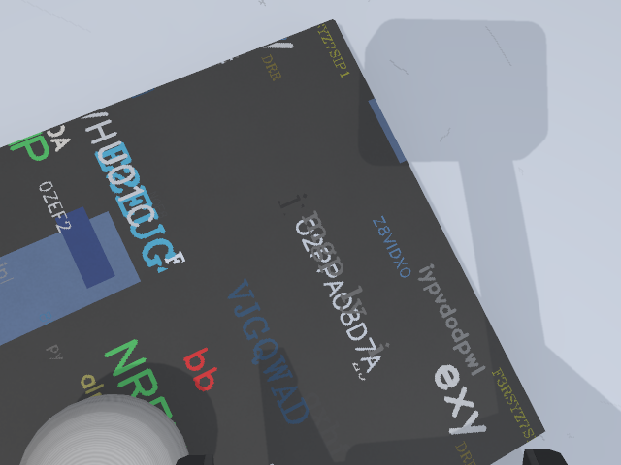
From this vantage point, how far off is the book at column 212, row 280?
205 mm
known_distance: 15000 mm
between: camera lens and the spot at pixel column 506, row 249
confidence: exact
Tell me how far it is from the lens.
It looks closer to 237 mm, so I'd double-check that 15000 mm.
